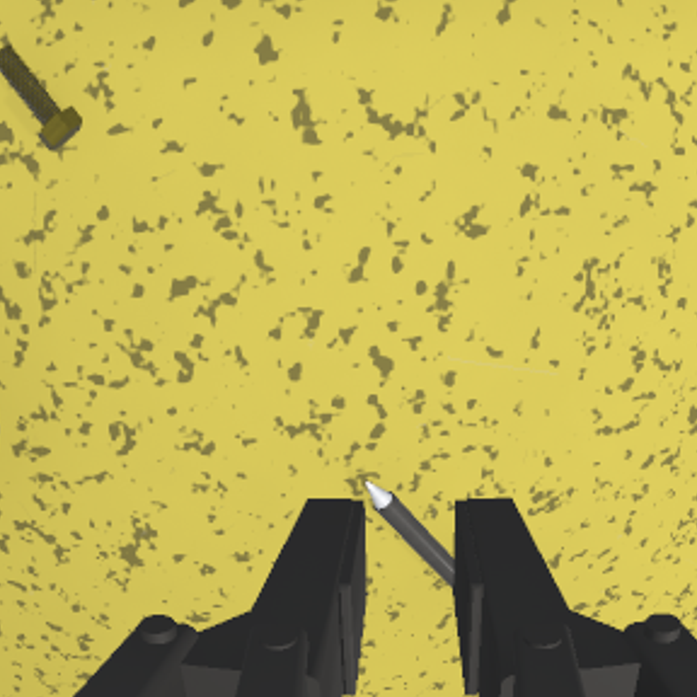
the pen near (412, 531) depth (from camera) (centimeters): 23.7
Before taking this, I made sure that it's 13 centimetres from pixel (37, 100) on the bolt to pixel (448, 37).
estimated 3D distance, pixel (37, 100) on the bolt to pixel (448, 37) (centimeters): 13
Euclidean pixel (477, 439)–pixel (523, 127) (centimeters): 11.5
